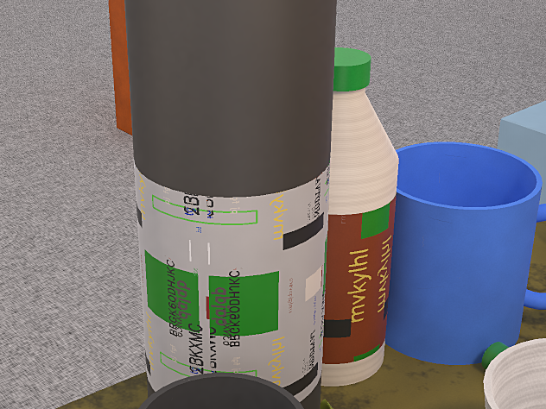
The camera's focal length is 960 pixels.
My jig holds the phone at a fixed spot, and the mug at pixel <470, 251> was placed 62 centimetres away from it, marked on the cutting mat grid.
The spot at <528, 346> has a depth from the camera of 52 centimetres.
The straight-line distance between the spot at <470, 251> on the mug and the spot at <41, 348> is 196.2 centimetres.
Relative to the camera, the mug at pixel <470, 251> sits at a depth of 62 centimetres.
